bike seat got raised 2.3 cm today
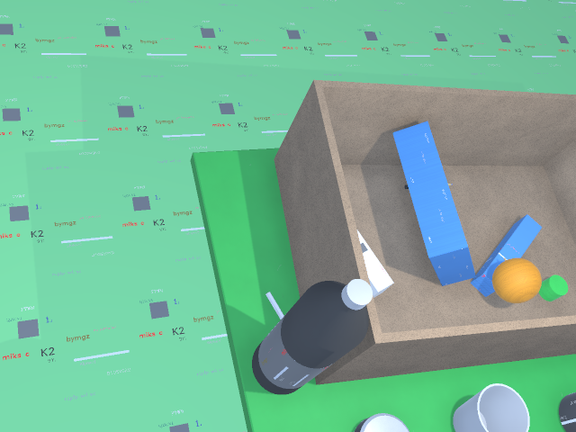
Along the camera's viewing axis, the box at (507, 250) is 109.8 cm out.
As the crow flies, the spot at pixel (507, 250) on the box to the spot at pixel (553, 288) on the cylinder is 10.7 cm.
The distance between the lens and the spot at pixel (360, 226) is 108.3 cm.
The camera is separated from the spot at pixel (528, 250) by 116.9 cm.
